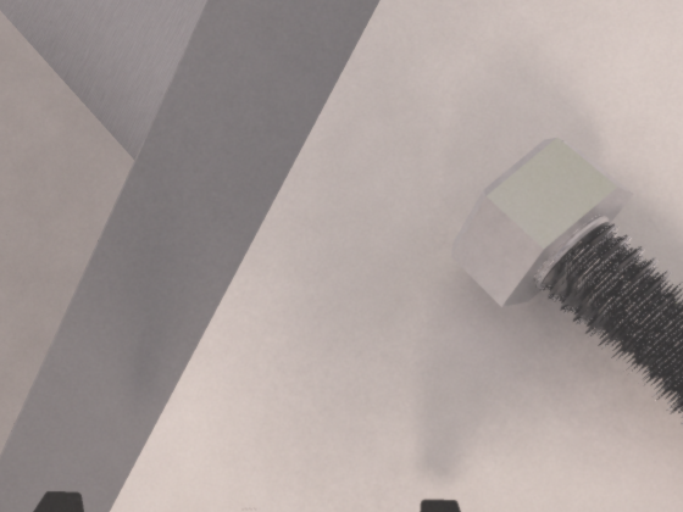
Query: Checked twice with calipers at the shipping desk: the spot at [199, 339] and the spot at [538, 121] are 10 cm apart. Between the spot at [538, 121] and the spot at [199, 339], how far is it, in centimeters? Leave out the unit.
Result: 10
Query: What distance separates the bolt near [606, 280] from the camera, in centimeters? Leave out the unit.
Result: 12.9
